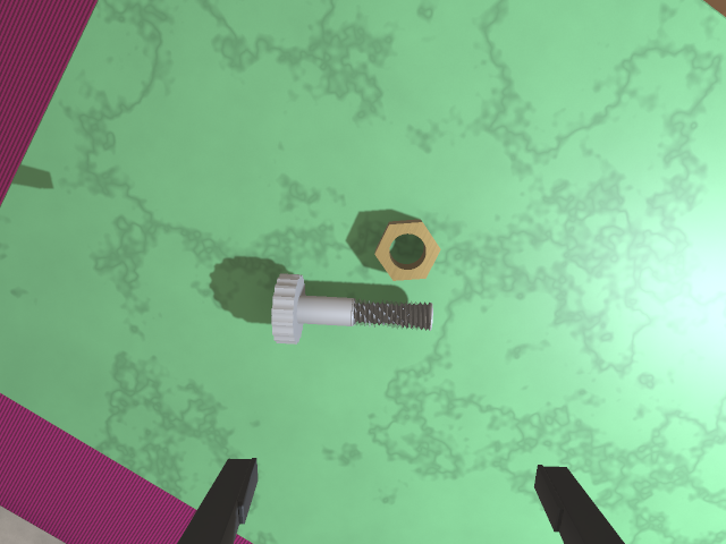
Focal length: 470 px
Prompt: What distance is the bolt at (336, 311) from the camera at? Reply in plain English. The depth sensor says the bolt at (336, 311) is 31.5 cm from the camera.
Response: The stated value is 31.5 cm.

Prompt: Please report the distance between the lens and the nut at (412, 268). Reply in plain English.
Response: The camera is 32.3 cm from the nut at (412, 268).

